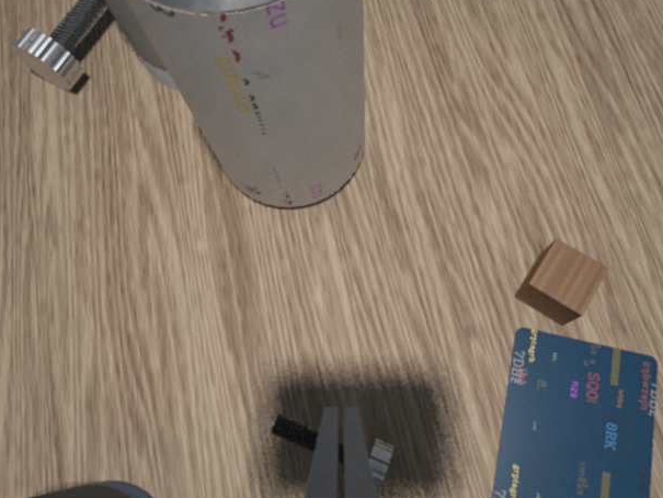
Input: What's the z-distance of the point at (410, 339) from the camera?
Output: 210 millimeters
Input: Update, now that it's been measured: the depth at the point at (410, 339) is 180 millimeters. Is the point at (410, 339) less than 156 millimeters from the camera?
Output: No
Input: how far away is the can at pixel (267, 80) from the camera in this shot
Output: 123 millimeters
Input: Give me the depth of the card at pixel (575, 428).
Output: 167 millimeters
